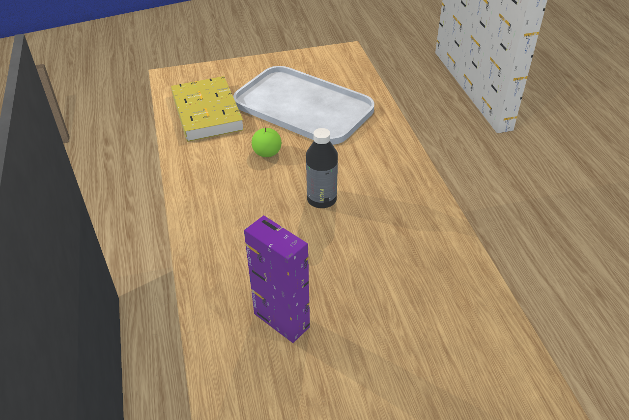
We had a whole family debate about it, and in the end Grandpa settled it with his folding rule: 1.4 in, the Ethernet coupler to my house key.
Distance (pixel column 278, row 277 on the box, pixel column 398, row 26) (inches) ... 111.3
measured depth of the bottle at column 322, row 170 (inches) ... 44.9
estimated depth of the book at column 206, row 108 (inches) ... 54.9
